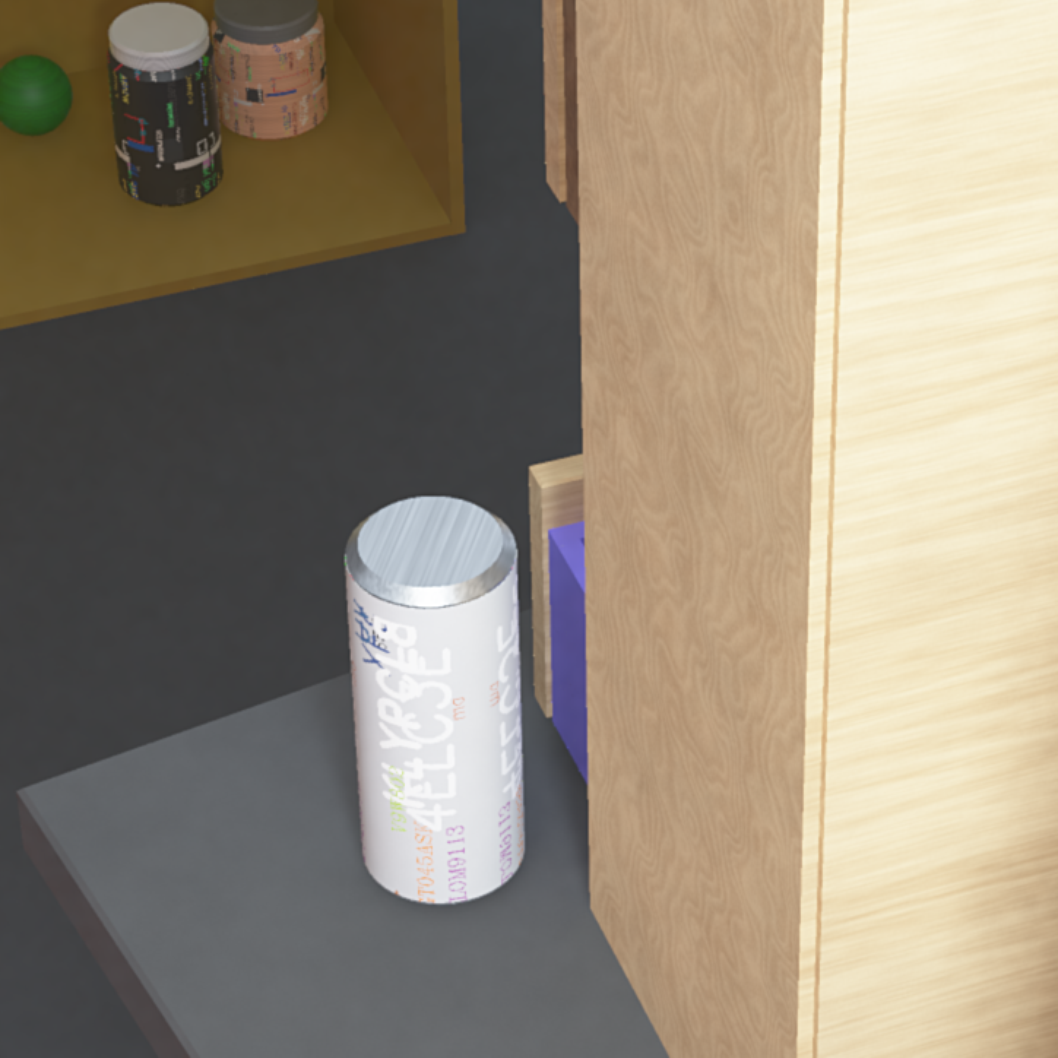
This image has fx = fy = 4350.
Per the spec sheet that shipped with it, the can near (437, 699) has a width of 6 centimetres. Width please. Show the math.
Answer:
Physical span ≈ 6.0 cm (as stated)
There's nothing to calculate: the width is 6.0 cm.
